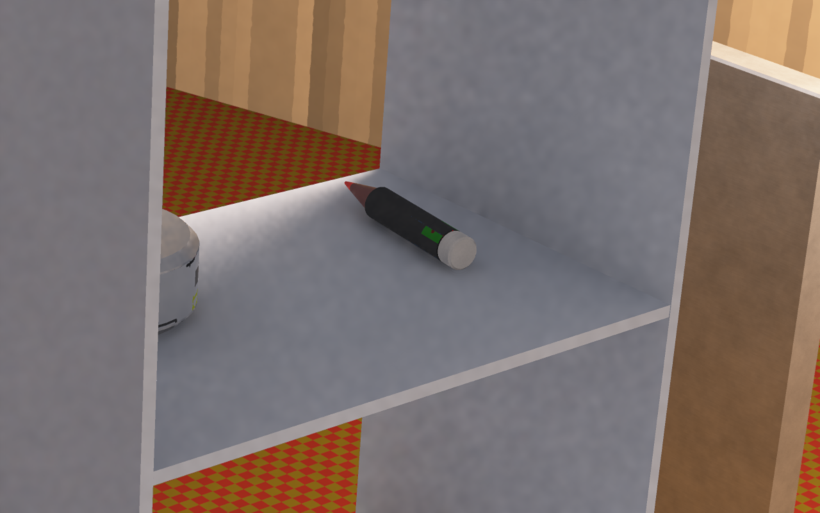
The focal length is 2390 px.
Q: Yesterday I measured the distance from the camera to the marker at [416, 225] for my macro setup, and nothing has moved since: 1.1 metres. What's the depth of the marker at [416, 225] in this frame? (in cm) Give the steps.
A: Depth = 110.0 cm (given)
No estimate is needed, so the answer is 110.0 cm.
